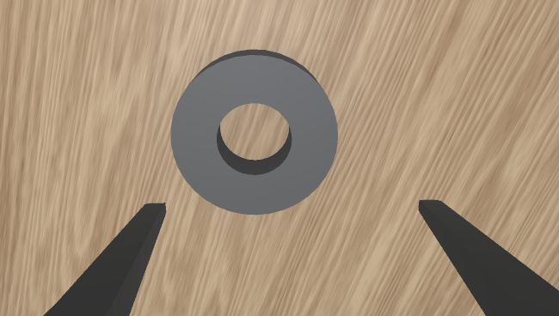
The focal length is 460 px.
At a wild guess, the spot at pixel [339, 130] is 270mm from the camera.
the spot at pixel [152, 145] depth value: 212mm.
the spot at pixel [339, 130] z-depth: 213mm.
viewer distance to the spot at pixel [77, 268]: 233mm.
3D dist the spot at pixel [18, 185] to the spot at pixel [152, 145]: 71mm.
